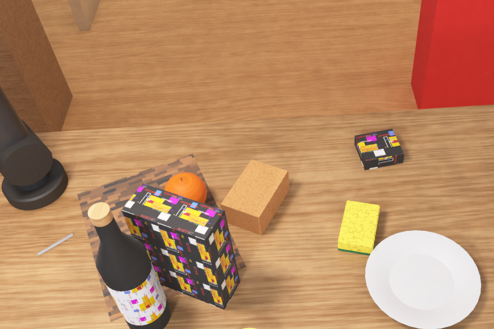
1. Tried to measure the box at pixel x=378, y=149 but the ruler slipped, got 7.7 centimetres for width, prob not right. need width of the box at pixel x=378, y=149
about 9.1 centimetres
